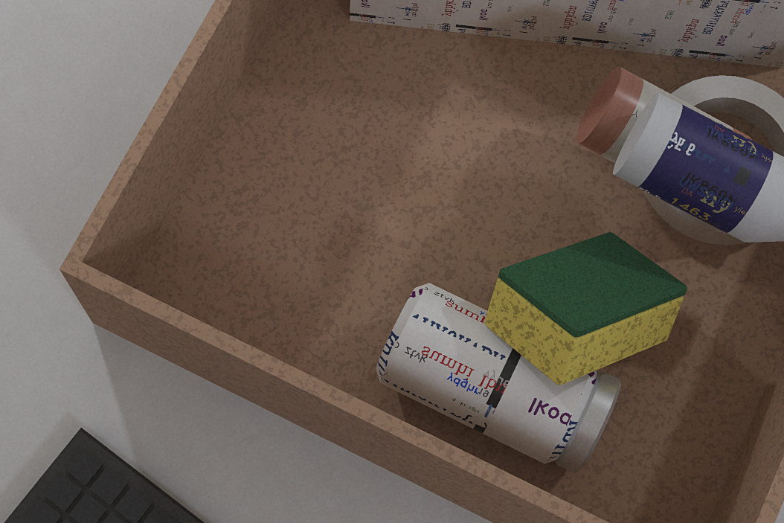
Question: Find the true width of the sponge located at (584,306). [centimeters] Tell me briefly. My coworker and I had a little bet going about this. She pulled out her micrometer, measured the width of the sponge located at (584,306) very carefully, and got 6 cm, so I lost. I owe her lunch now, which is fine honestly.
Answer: 6 cm wide.

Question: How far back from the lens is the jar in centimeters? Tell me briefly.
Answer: The camera is 67.3 cm from the jar.

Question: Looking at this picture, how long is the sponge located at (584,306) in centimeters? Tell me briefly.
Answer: It's 8.8 cm long.

